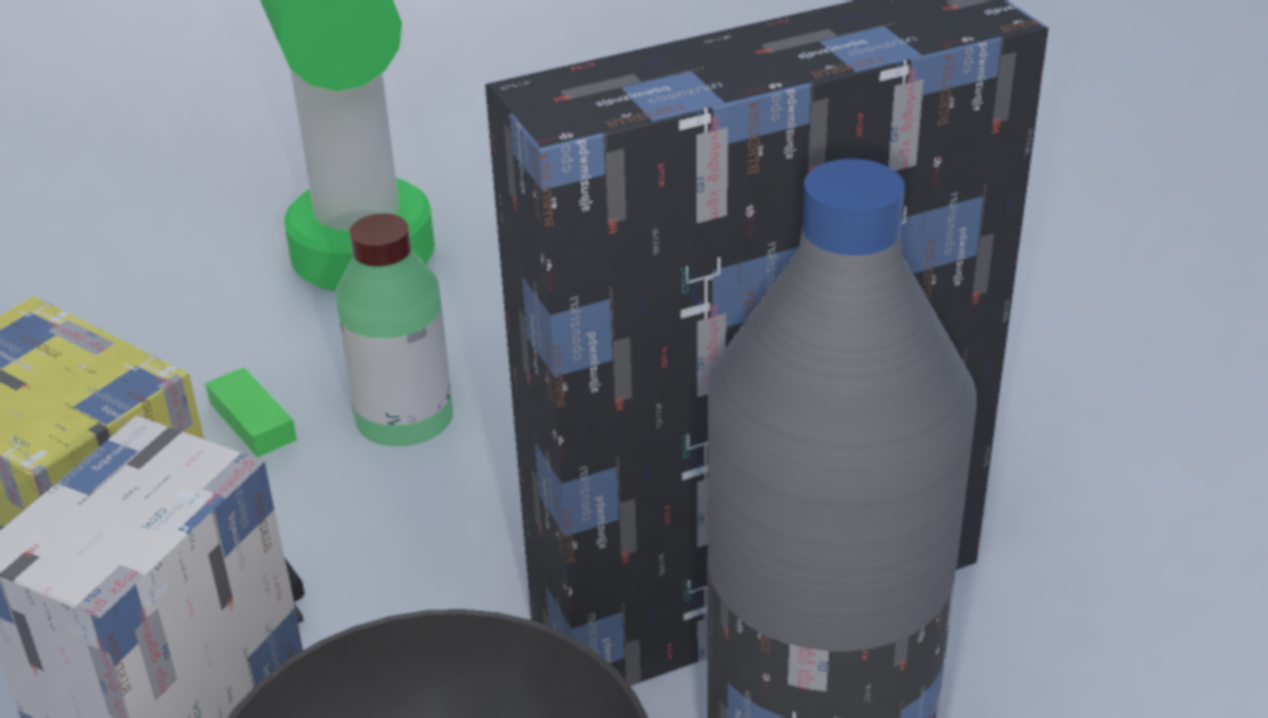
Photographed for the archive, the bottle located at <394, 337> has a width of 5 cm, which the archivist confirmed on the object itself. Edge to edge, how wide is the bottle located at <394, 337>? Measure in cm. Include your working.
True size ~ 5.0 cm (given)
There's nothing to calculate: the width is 5.0 cm.
